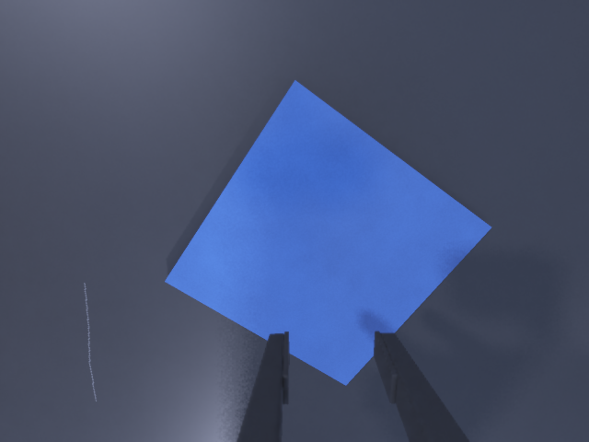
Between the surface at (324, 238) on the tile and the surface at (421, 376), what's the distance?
Approx. 8.6 centimeters
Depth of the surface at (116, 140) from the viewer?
Approx. 14.9 centimeters
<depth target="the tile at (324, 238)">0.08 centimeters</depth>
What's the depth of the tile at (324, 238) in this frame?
I think there's been a mix-up: it looks like 15.8 centimeters, not 0.08 centimeters.
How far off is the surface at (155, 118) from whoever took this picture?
Approx. 14.6 centimeters
